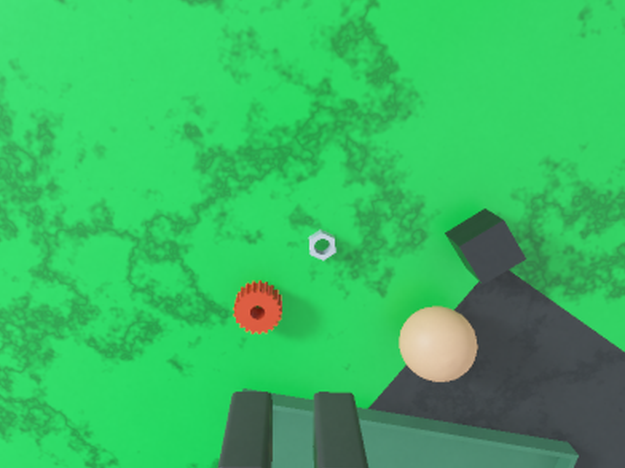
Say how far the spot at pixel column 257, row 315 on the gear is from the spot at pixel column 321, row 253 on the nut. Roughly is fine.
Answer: It comes to 7 centimetres.
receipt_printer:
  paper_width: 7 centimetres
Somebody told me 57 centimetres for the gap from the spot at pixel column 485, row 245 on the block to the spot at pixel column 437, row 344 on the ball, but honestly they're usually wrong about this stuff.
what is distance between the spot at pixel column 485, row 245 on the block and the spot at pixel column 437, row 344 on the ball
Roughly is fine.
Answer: My estimate is 8 centimetres.
